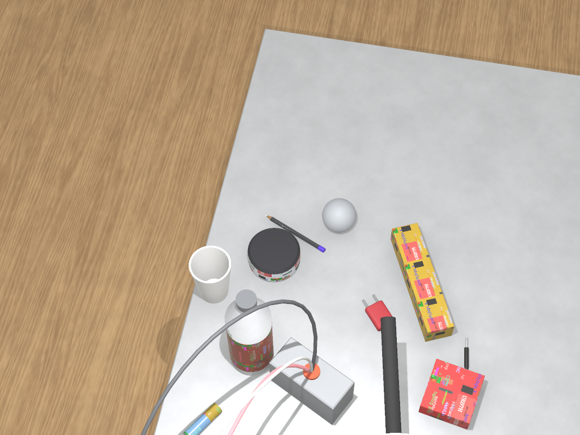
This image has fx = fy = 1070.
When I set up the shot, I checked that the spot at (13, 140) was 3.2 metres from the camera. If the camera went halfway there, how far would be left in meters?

1.6 metres

